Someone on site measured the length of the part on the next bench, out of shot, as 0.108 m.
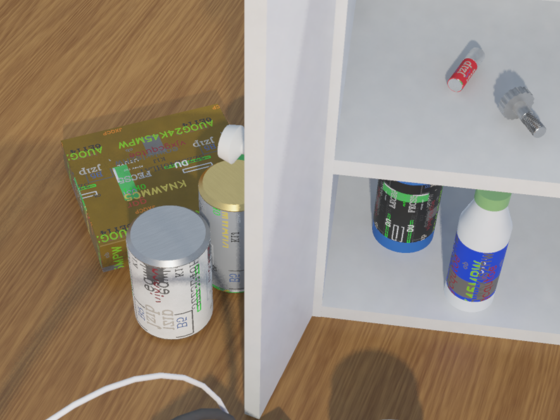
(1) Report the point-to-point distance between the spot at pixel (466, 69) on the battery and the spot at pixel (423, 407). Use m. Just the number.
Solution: 0.297
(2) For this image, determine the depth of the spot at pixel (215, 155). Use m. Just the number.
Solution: 1.094
